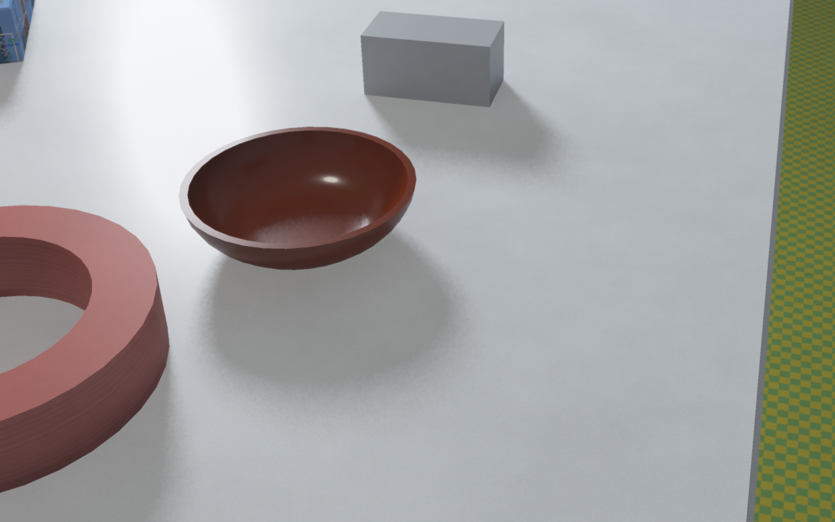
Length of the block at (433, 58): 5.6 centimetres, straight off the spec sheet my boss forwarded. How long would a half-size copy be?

2.8 centimetres

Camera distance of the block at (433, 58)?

43.4 centimetres

